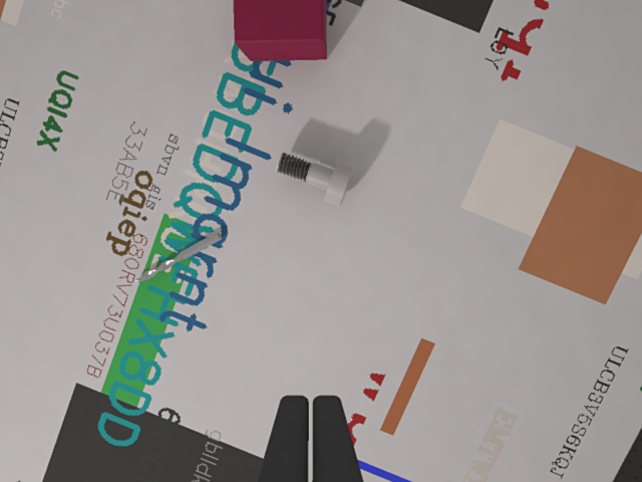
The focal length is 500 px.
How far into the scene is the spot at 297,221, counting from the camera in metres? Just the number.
0.281

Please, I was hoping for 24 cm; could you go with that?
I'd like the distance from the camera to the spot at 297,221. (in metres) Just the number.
0.281

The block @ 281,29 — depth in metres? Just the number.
0.229

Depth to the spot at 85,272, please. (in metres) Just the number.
0.292

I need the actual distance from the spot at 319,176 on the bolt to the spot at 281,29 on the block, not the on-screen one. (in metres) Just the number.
0.073

